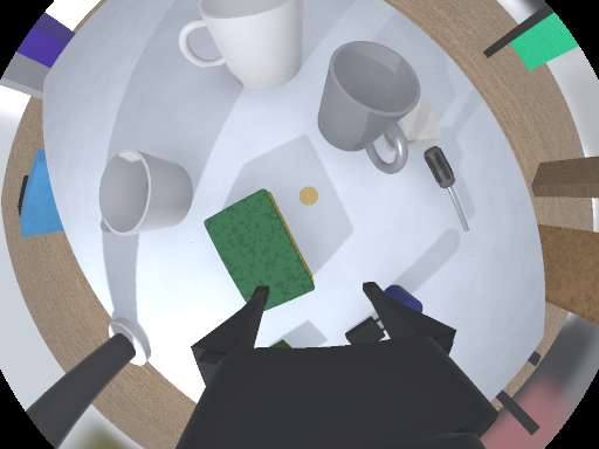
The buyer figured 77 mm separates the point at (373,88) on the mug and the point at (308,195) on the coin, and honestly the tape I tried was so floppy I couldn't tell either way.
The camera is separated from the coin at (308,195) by 214 mm.
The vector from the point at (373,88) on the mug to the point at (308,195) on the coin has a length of 134 mm.
